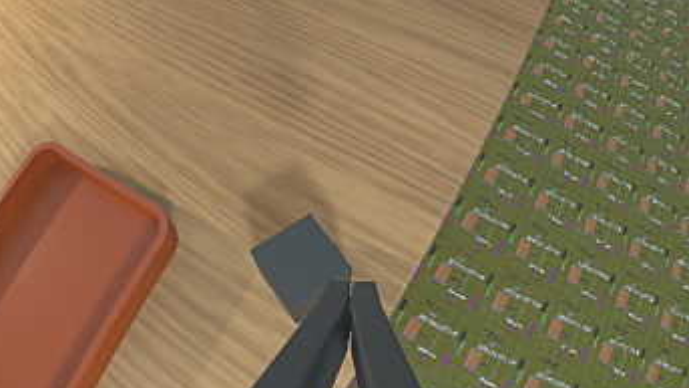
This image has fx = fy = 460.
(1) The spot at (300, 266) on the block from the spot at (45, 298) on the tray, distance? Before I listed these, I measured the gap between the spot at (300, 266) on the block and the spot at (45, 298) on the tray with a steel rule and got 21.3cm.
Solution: 21.3cm.
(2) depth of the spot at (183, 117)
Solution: 39.1cm.
